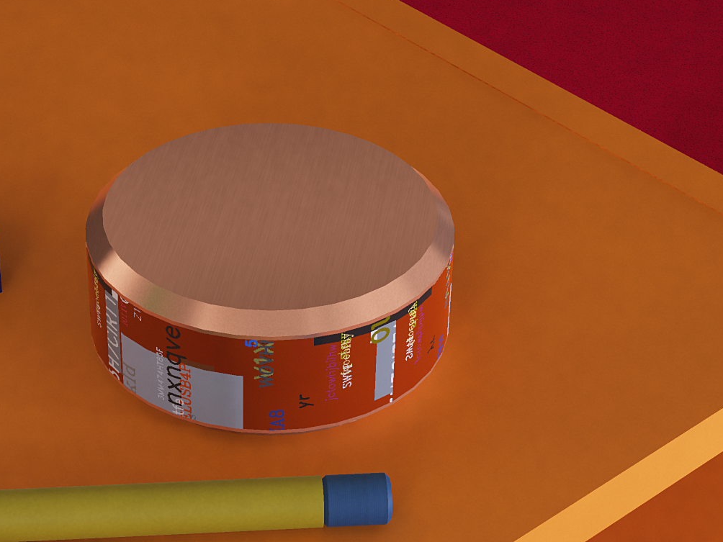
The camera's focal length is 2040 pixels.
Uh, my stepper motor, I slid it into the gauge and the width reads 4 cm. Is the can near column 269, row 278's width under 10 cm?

Yes

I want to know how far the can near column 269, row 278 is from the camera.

Approx. 45 cm

